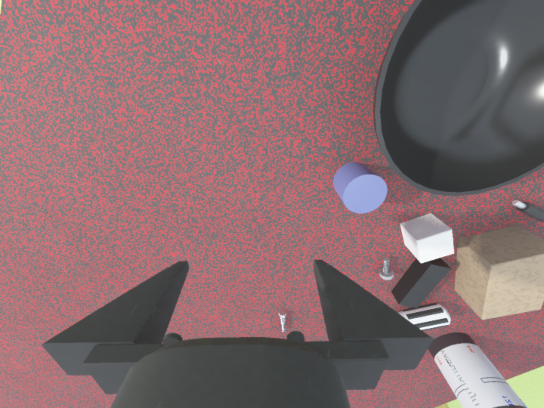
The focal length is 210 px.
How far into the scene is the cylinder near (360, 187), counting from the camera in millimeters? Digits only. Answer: 165
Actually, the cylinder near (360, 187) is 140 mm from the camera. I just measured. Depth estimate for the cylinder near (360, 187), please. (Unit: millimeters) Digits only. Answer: 140
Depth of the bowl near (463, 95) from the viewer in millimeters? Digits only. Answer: 135
